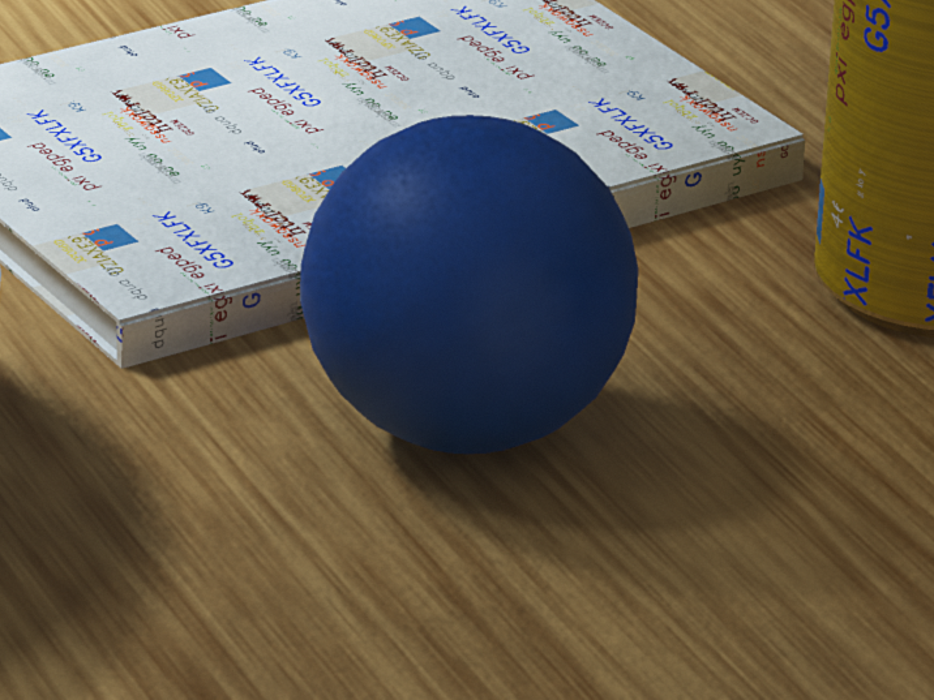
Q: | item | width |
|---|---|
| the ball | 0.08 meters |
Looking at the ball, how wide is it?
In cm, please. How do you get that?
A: True size = 8.0 cm (given)
So the width is 8.0 cm.
